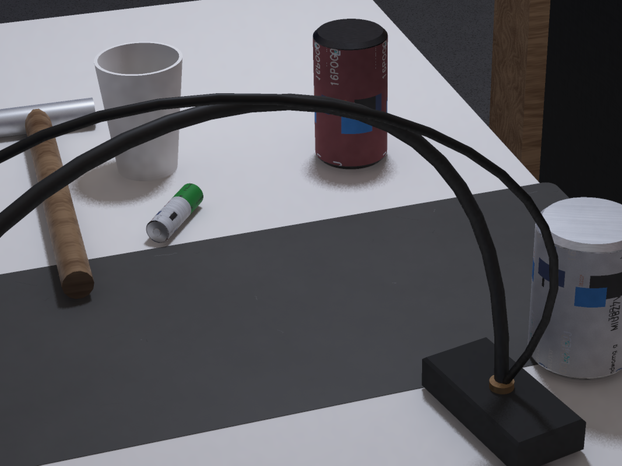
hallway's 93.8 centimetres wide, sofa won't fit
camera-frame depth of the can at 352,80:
125.2 centimetres
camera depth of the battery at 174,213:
119.6 centimetres
